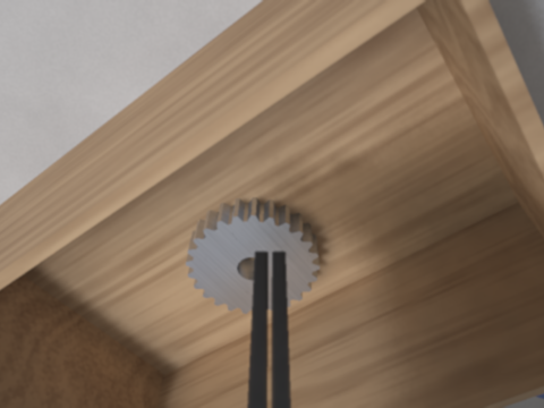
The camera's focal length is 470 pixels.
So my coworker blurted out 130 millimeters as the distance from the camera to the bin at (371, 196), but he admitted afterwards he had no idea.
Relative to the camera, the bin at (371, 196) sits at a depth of 161 millimeters.
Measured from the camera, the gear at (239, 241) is 160 millimeters away.
